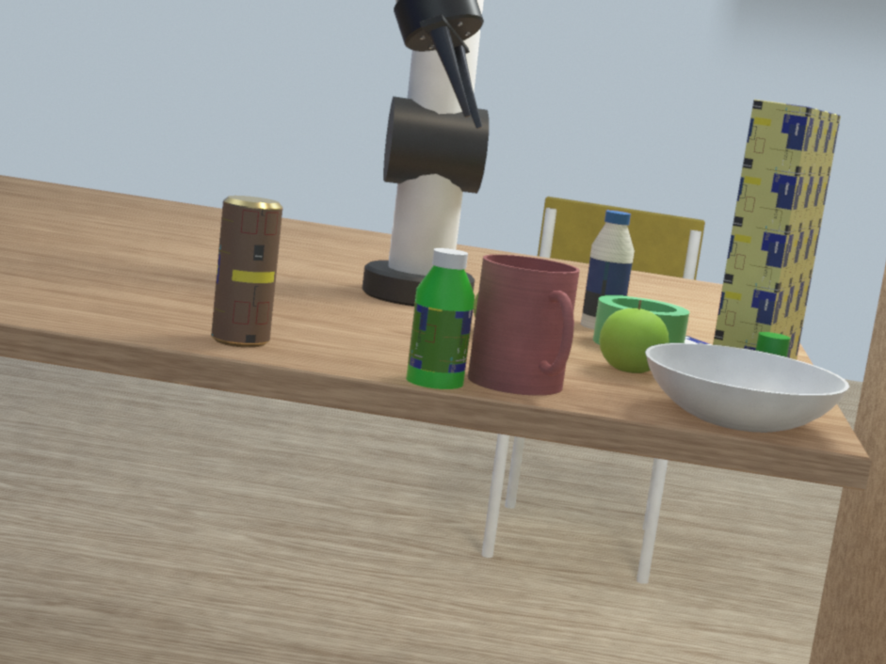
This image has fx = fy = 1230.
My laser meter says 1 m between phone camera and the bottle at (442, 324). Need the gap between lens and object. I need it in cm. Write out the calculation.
Distance from the camera ≈ 100.0 cm (as stated)
Answer: 100.0 cm
